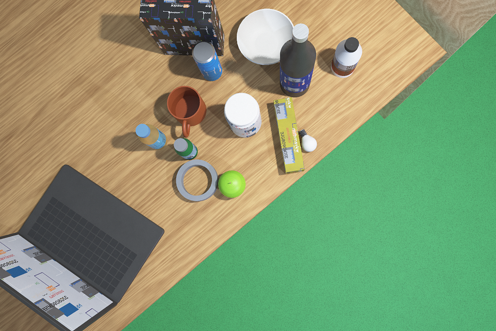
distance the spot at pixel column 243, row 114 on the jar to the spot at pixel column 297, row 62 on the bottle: 16.4 cm
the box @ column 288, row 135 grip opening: 4.5 cm
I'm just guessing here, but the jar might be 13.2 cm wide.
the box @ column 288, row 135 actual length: 18.1 cm
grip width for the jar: 7.7 cm
